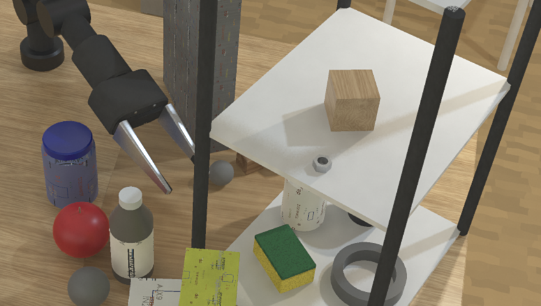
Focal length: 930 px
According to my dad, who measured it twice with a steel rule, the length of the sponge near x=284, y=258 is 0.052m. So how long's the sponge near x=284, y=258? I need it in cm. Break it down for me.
Physical span = 5.2 cm (given)
Answer: 5.2 cm
